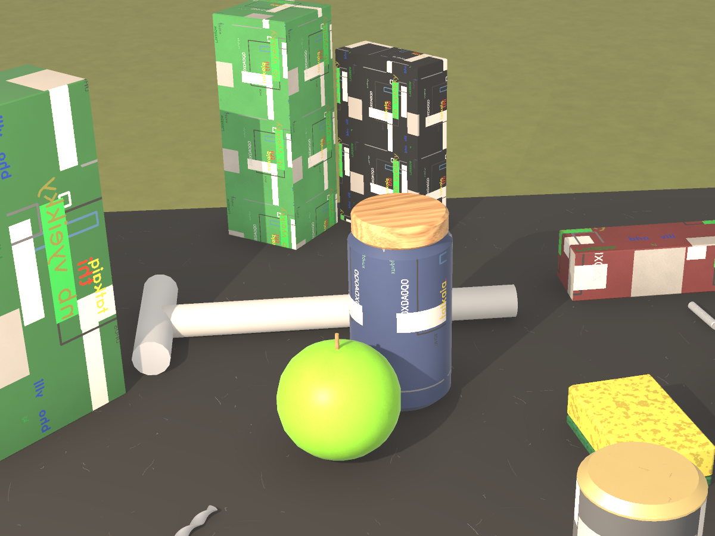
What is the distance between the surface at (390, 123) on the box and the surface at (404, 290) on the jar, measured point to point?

0.291m or so.

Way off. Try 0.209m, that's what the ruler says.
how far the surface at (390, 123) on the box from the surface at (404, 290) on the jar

The answer is 0.209m.

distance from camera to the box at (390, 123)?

That's 0.722m.

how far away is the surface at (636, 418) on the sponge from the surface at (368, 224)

It comes to 0.145m.

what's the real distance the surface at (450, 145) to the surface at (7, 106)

Straight line: 1.834m.

